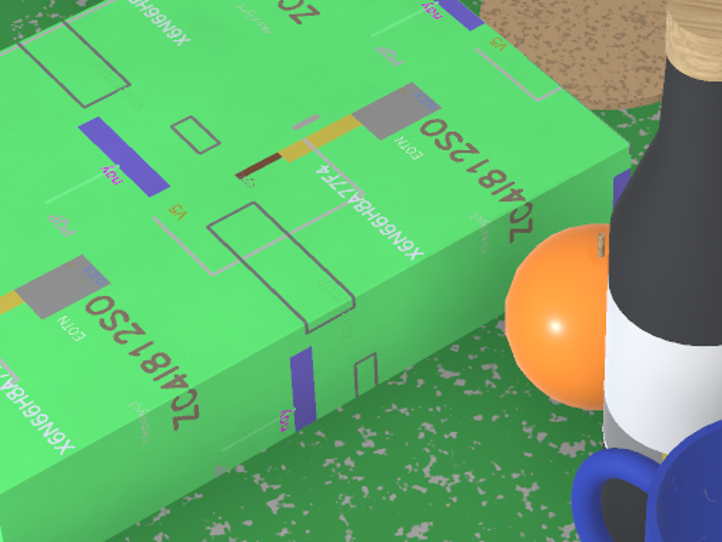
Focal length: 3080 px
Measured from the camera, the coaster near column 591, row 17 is 1.256 meters away.
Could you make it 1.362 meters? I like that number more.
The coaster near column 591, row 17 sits 1.256 meters from the camera.
